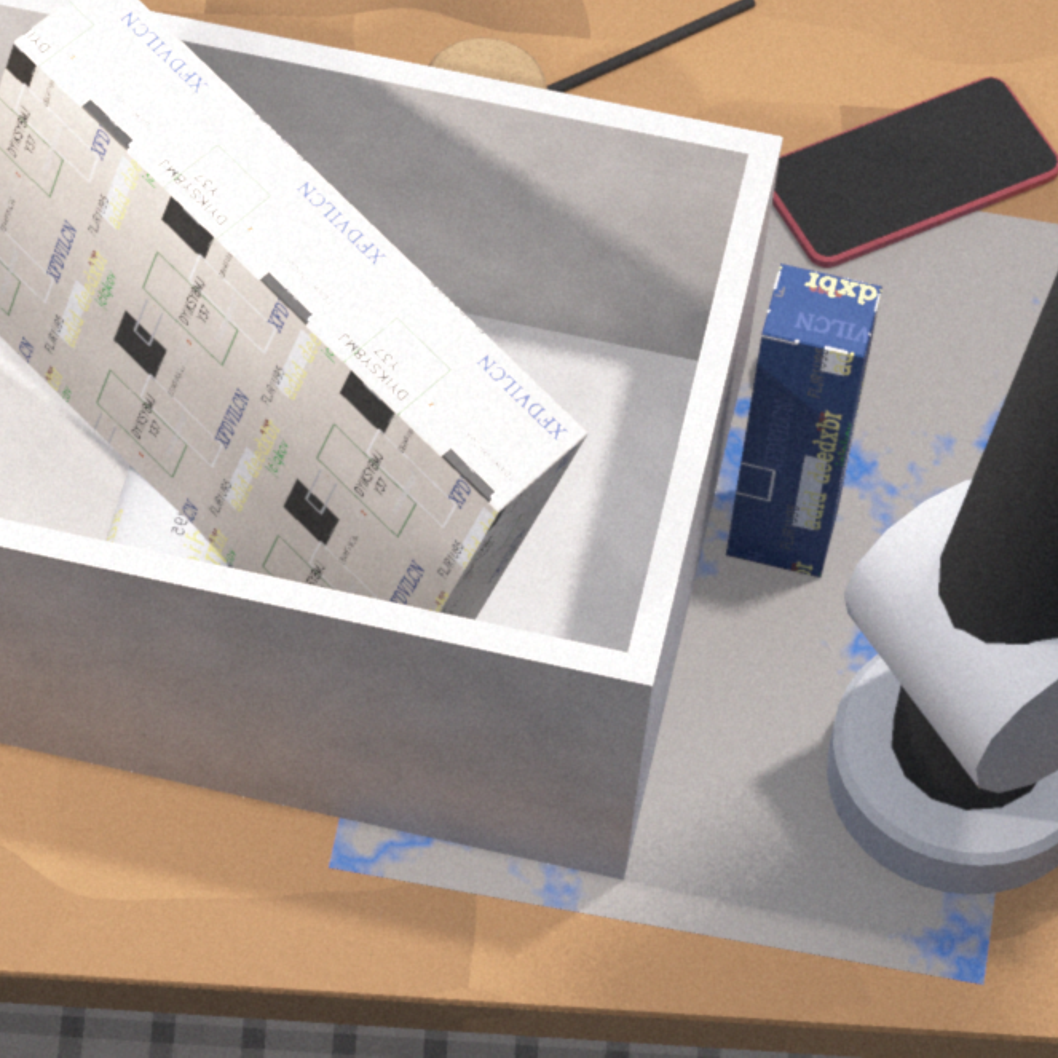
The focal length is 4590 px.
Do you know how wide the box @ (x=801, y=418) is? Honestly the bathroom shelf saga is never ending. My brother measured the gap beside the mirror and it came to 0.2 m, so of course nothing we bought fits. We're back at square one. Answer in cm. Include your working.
Depth ≈ 205.9 cm
Opposite edges: (749, 410), (853, 431)
Span in pixels = √((853 - 749)² + (431 - 410)²) = 106 px
Actual span = depth × span in pixels / focal length = 205.9 × 106 / 4590 = 4.8 cm
